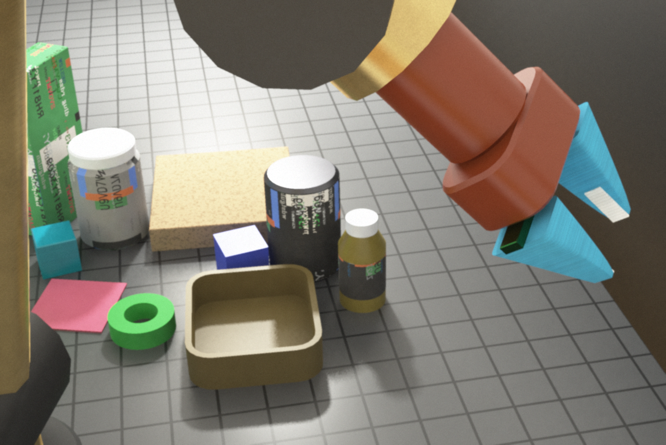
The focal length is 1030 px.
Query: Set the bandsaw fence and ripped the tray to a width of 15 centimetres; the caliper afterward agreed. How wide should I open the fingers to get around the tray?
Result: 15 centimetres
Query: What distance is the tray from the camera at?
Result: ~121.4 centimetres
